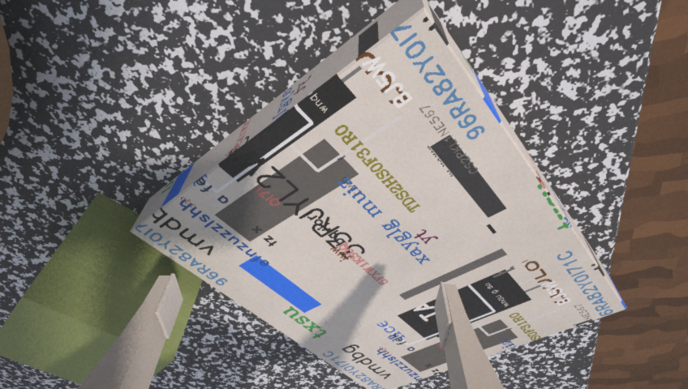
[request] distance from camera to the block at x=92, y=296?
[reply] ~6.6 inches
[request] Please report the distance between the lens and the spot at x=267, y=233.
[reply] ~7 inches
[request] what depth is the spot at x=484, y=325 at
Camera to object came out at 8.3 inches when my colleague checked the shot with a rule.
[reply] 8.3 inches
